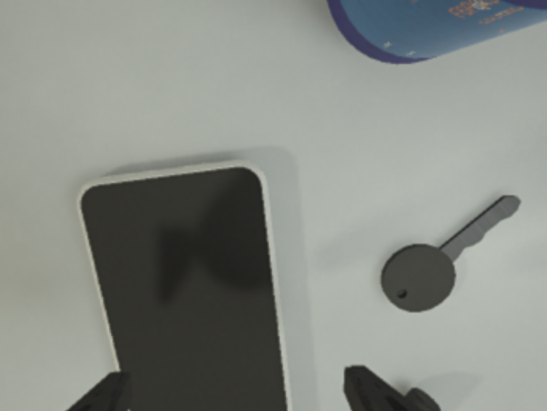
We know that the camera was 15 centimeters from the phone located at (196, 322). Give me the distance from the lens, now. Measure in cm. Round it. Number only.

15

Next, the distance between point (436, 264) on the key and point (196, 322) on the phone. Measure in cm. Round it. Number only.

9

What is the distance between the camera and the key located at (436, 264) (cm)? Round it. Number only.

16

